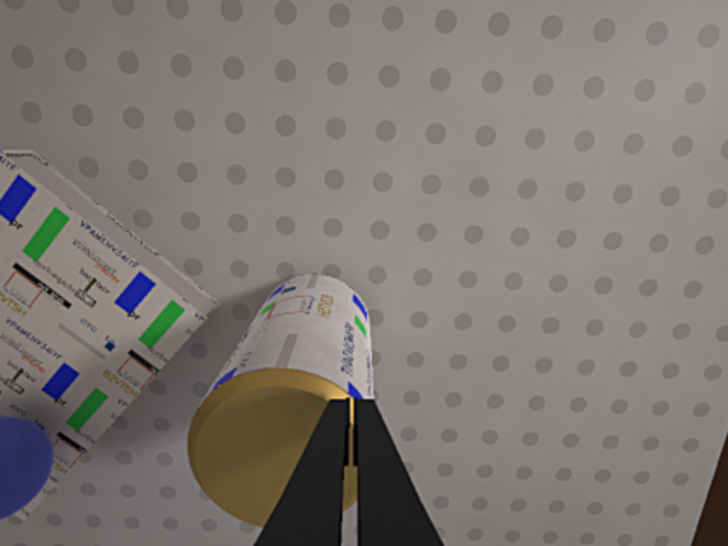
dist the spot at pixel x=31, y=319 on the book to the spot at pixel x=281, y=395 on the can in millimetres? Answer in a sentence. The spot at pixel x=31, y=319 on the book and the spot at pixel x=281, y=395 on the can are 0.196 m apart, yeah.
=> The segment joining the spot at pixel x=31, y=319 on the book and the spot at pixel x=281, y=395 on the can has a length of 196 millimetres.
